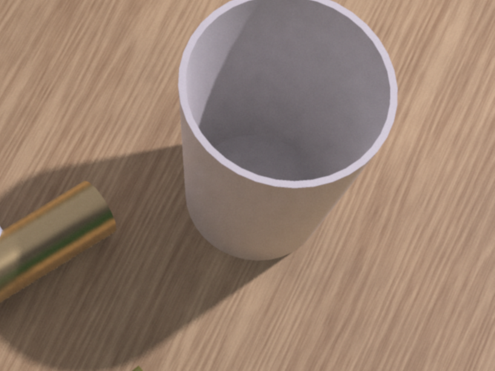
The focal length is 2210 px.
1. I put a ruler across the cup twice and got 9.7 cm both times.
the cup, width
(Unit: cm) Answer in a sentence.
It's 9.7 centimeters, as stated.
